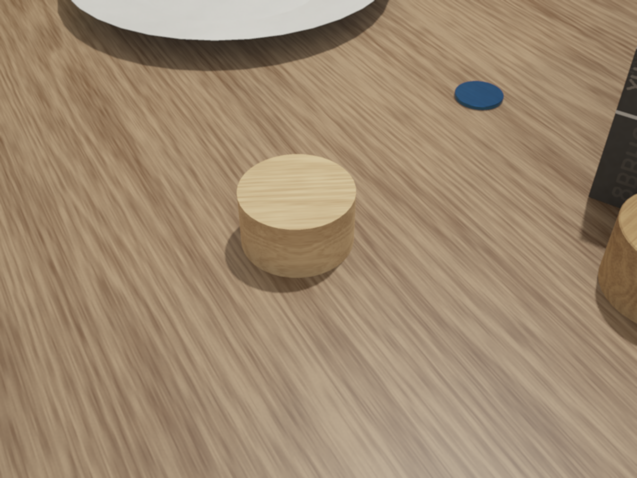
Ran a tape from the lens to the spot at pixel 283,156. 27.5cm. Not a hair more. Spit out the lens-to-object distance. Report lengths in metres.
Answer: 0.275 metres
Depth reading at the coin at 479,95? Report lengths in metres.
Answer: 0.345 metres
